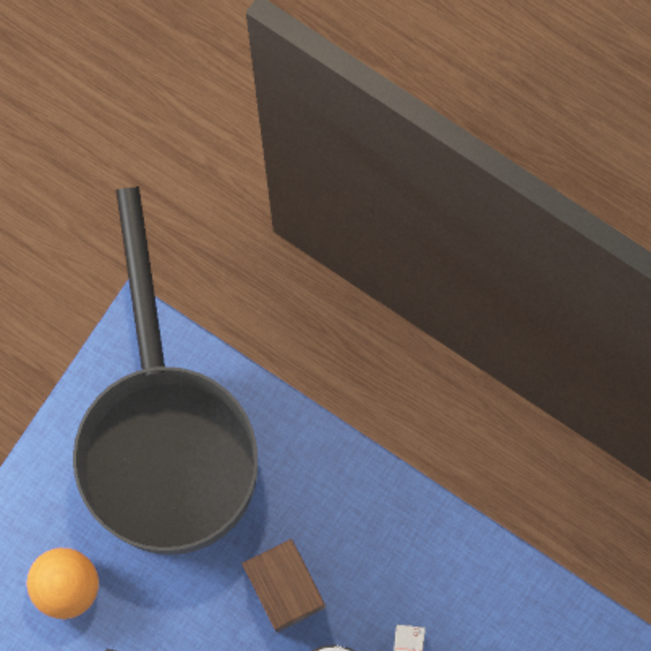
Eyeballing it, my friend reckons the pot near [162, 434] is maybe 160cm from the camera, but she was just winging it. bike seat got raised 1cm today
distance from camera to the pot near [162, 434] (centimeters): 316
